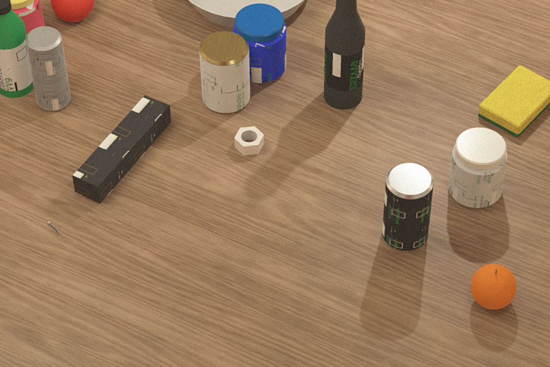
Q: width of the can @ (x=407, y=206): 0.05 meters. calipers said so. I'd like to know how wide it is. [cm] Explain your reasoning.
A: Physical size = 5.0 cm, as given
No estimate is needed, so the answer is 5.0 cm.
